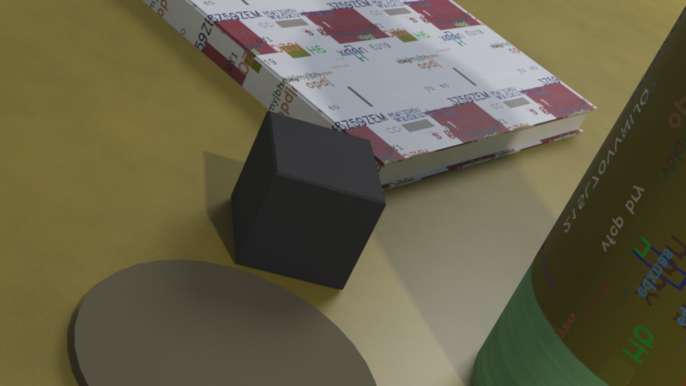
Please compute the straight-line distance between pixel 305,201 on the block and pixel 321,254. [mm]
21

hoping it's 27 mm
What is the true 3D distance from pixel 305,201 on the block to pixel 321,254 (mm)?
21

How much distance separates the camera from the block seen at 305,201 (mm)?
377

